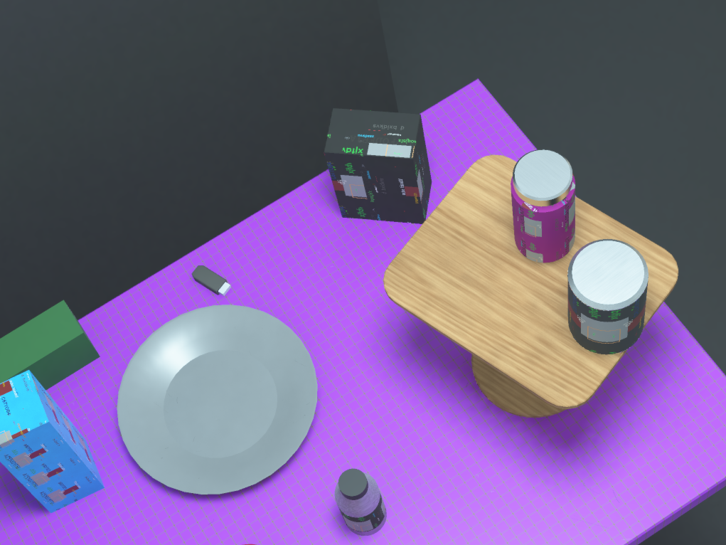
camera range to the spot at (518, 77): 2.9 meters
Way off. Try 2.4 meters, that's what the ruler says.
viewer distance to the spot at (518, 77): 2.4 meters
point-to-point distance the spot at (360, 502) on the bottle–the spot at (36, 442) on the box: 0.3 meters
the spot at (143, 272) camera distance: 2 meters
